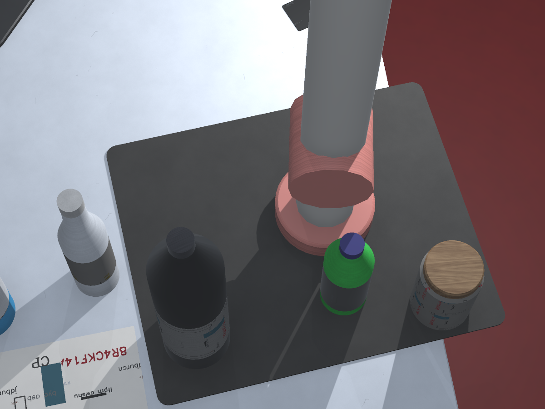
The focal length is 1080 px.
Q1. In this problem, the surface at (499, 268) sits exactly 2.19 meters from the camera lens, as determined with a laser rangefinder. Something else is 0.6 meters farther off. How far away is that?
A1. It works out to 2.79 meters.

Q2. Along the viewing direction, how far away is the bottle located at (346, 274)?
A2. The depth is 1.32 meters.

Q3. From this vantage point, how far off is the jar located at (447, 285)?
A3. It's 1.32 meters away.

